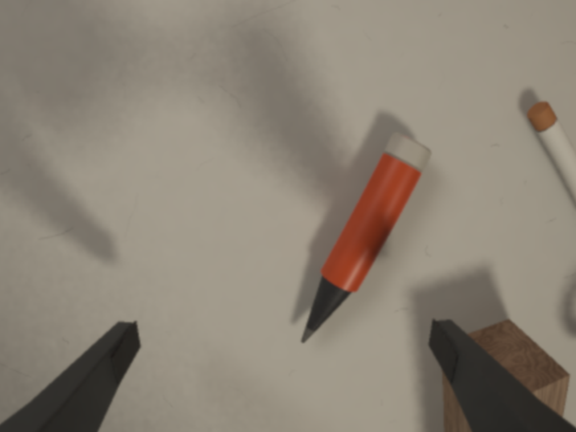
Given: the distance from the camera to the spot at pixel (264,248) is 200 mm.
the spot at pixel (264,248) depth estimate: 200 mm
